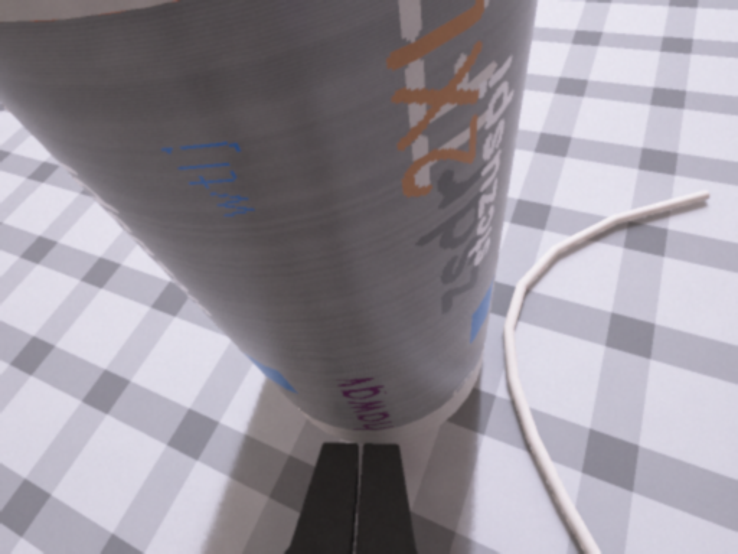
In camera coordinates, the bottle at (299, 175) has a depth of 3.7 centimeters.
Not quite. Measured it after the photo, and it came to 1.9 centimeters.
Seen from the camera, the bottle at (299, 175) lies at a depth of 1.9 centimeters.
